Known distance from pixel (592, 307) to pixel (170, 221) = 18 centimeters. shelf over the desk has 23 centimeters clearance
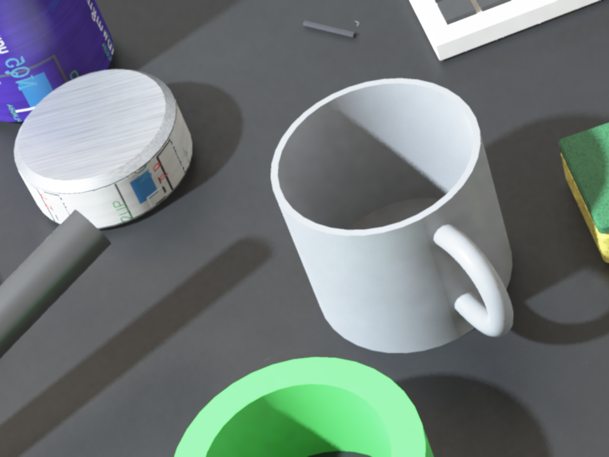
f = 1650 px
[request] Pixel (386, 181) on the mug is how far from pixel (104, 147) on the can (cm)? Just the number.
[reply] 11.8
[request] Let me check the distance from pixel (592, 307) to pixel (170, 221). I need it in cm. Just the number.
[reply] 18
